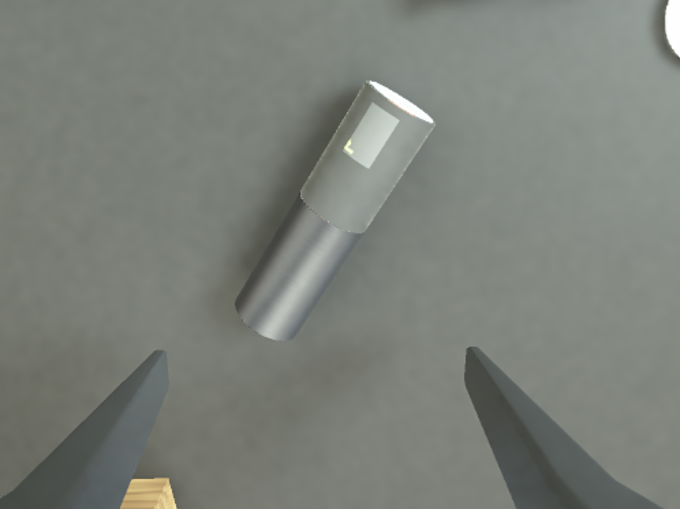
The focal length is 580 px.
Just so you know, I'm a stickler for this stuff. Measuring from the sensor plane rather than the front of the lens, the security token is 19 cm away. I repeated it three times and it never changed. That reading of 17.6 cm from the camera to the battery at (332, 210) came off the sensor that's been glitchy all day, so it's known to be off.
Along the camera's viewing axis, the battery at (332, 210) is 12.9 cm out.
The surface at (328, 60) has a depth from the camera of 13.4 cm.
